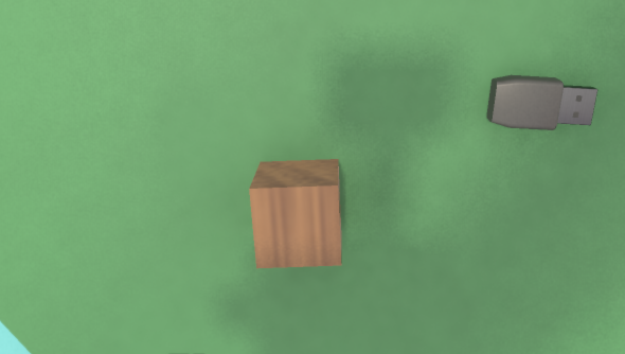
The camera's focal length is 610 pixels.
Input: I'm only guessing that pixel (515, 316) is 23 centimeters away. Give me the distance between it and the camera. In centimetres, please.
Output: 22.6 cm
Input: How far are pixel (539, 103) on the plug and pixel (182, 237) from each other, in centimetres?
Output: 13.1 cm
